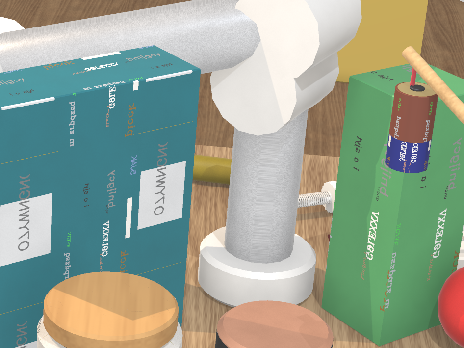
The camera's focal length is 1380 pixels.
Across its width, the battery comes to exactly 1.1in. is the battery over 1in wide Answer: yes
